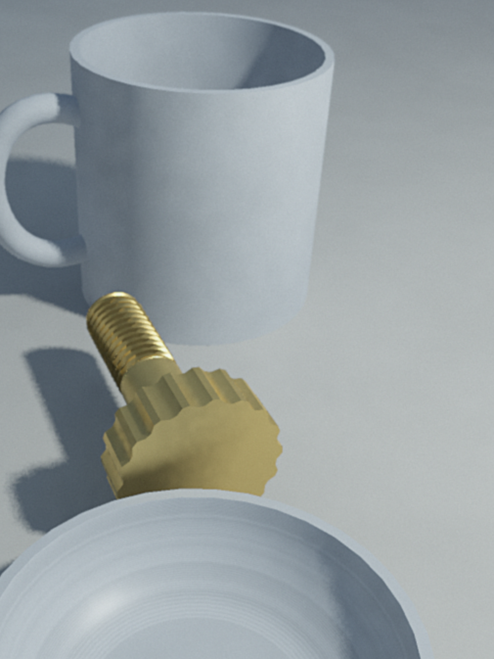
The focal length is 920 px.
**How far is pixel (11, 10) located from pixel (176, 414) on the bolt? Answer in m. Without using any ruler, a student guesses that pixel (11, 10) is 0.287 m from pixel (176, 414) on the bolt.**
0.554

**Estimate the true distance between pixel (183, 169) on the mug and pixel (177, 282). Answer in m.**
0.042

